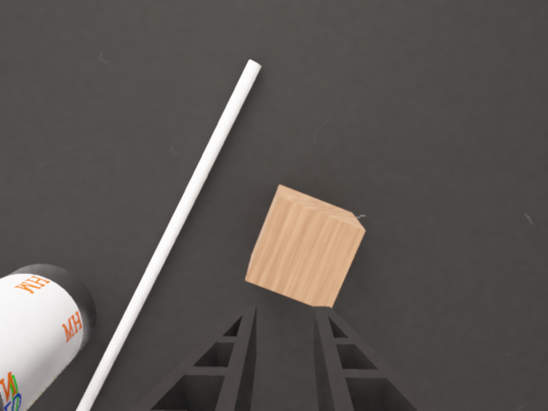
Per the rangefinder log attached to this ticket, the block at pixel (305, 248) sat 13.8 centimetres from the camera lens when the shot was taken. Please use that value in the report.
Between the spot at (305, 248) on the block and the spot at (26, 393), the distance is 8.7 centimetres.
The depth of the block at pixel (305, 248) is 13.8 centimetres.
